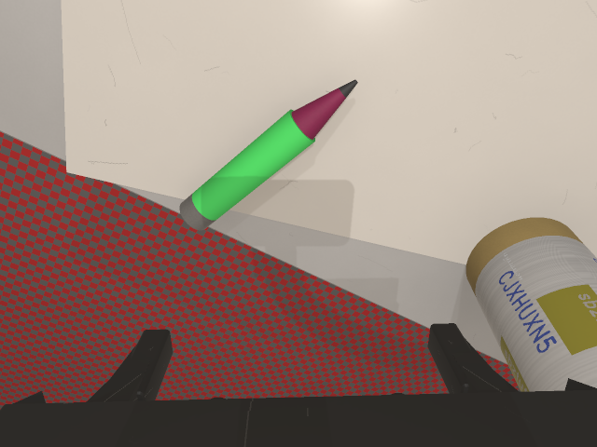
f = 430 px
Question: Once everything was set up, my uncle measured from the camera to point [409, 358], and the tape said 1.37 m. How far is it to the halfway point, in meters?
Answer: 0.685

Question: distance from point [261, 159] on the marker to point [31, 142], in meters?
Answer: 0.093

